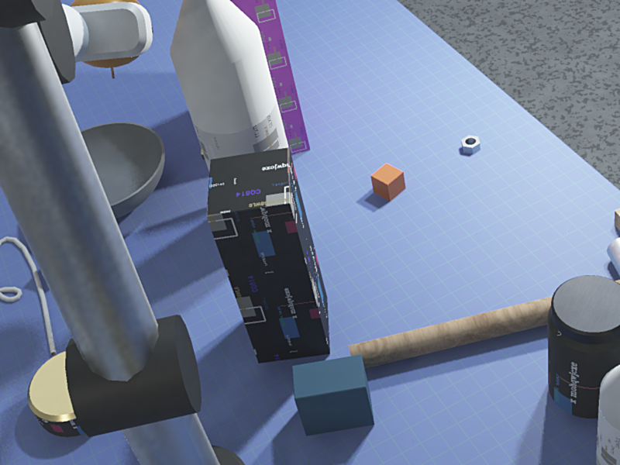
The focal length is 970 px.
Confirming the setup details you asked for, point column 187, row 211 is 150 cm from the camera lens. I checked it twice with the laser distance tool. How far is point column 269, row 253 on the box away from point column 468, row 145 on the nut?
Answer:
As the crow flies, point column 269, row 253 on the box to point column 468, row 145 on the nut is 48.1 cm.
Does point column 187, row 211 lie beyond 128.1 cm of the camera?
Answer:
Yes
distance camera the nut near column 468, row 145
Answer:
In camera coordinates, the nut near column 468, row 145 has a depth of 147.2 cm.
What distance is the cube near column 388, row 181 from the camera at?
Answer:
Along the camera's viewing axis, the cube near column 388, row 181 is 141.5 cm out.
